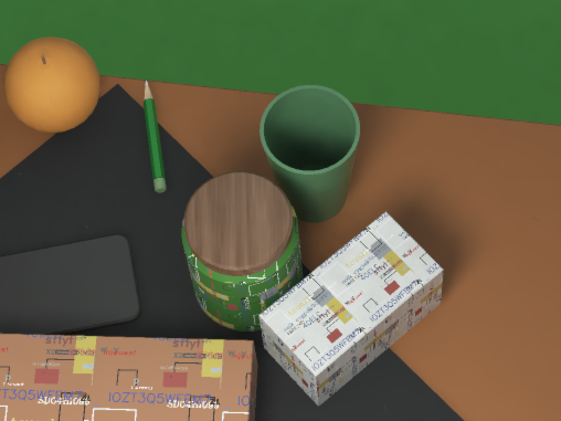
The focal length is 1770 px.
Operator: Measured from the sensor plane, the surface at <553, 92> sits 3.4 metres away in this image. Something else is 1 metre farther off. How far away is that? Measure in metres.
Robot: 4.4 metres.
